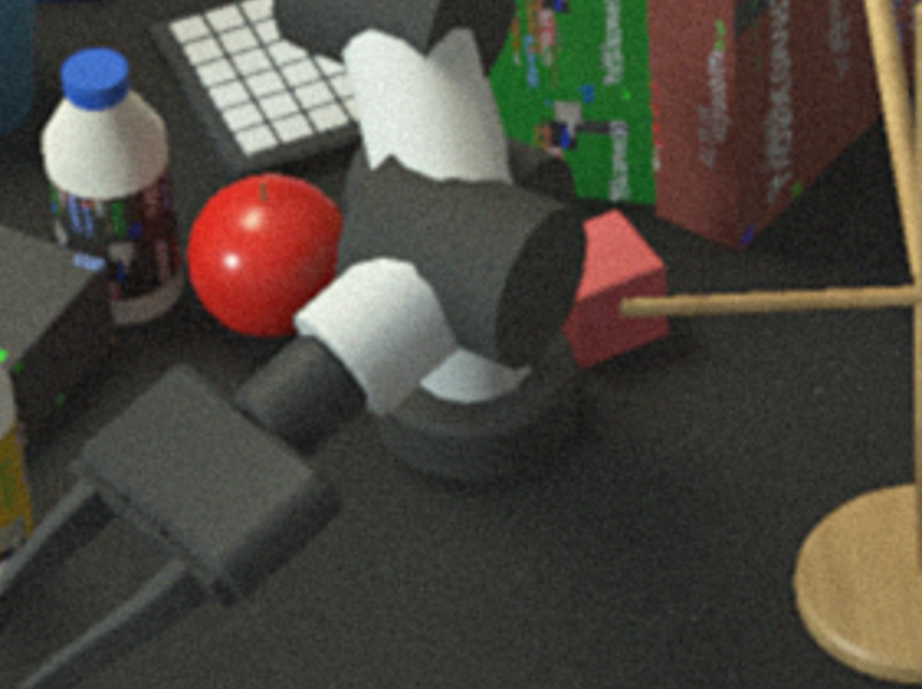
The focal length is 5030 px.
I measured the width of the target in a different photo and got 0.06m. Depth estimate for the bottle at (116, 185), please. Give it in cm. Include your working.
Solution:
Physical span ≈ 5.4 cm
Endpoints: (54, 194), (168, 178)
Span in pixels = √((168 - 54)² + (194 - 178)²) = 115 px
Depth = focal length · physical span / span in pixels = 5030 · 5.4 / 115 = 236.2 cm
